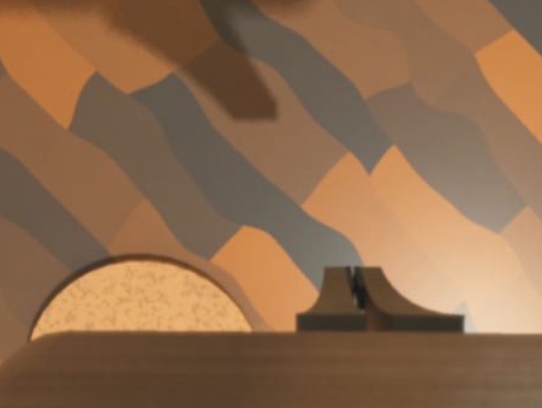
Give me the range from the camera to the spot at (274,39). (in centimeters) 22
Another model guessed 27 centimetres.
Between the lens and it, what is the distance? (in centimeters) 22
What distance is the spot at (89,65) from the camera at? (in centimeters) 22
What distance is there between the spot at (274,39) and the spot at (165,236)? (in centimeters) 9
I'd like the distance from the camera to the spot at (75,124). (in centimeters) 23
